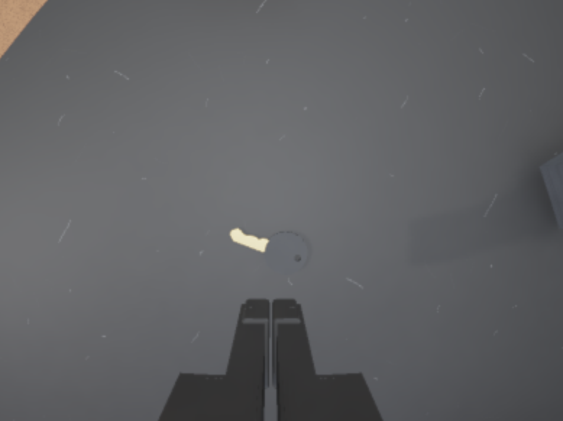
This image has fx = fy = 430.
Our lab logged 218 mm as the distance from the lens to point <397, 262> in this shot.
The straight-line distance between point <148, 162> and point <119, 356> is 111 mm.
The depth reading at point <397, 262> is 218 mm.
